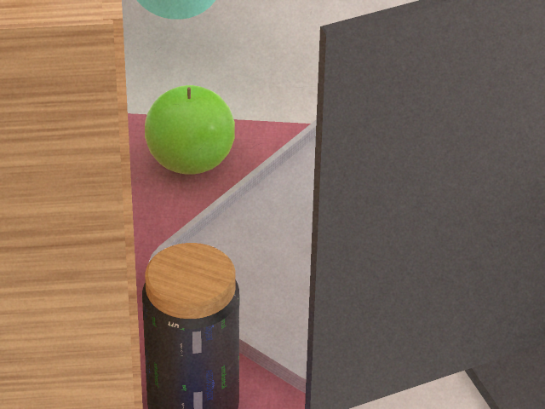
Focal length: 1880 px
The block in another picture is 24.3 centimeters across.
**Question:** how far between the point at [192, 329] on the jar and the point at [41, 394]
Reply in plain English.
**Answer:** 11.1 centimeters

